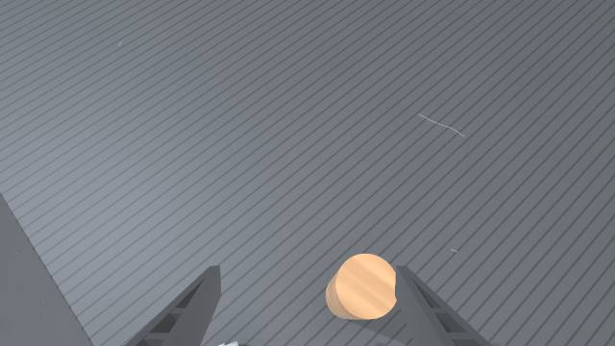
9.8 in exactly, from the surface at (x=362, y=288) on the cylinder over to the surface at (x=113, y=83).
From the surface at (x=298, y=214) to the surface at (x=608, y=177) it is 8.9 in.
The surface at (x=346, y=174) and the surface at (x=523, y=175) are 5 in apart.
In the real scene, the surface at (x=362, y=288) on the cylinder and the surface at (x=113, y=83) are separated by 9.8 in, point to point.
